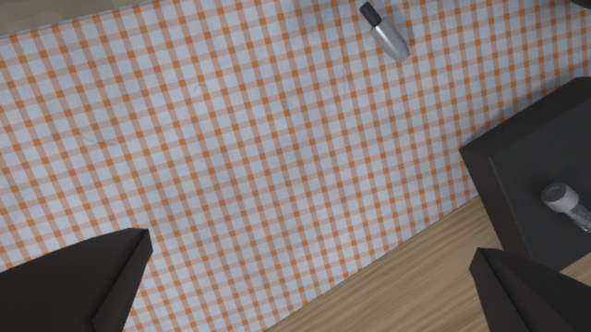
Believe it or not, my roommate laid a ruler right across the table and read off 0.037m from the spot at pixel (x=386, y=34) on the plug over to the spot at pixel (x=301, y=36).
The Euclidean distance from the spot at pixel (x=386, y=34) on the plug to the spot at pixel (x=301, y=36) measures 0.037m.
